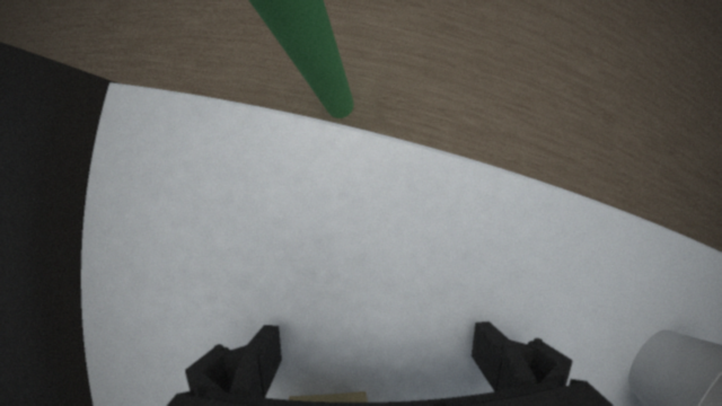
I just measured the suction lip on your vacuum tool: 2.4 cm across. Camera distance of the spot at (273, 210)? 17.5 cm
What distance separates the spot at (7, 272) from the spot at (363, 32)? 109.3 cm
